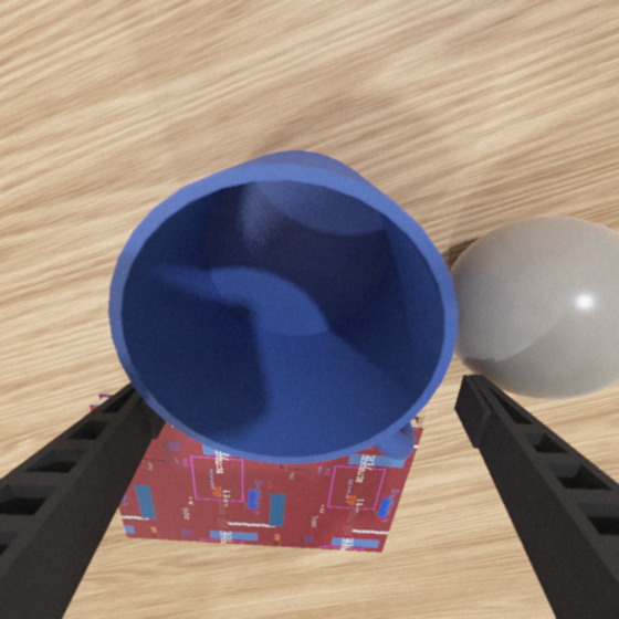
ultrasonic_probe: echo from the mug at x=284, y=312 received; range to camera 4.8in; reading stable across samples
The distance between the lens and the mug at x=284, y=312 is 4.8in.
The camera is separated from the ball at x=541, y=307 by 2.9in.
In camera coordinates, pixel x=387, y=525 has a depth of 6.9in.
